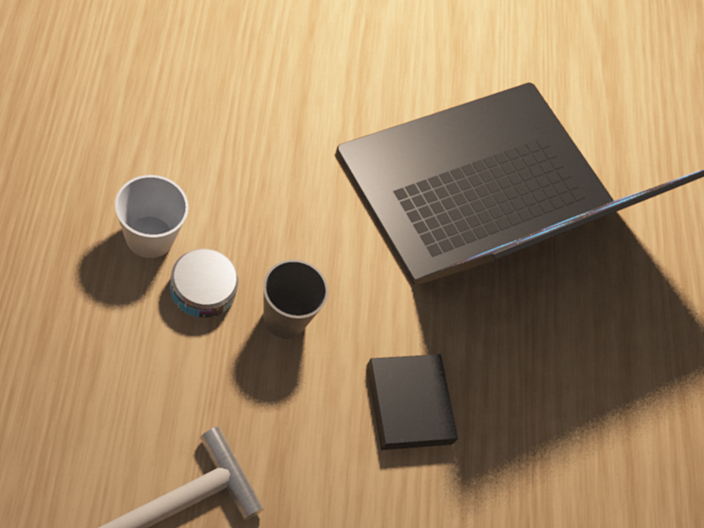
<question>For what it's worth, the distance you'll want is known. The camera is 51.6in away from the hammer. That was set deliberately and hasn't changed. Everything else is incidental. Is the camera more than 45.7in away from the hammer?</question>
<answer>Yes.</answer>
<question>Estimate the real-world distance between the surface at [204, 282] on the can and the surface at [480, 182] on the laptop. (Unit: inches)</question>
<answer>20.2in.</answer>
